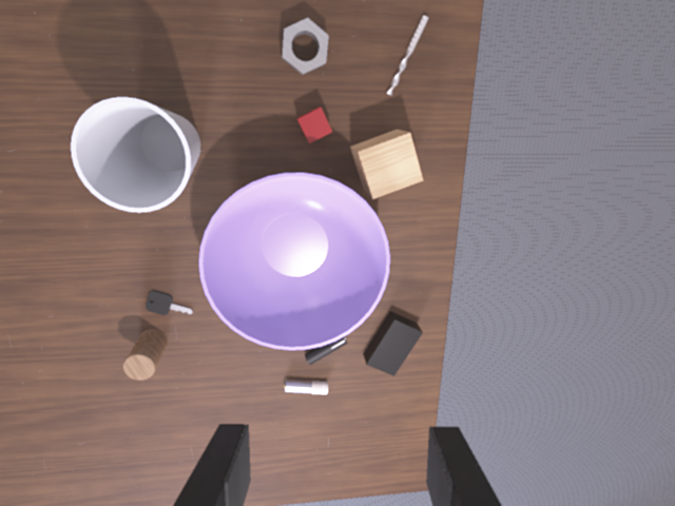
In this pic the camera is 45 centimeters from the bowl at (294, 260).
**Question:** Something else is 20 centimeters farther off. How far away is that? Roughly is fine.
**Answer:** 65 centimeters.

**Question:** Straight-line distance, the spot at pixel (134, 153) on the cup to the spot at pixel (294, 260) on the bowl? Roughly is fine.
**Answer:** About 18 centimeters.

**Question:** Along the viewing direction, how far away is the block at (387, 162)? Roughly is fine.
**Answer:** About 38 centimeters.

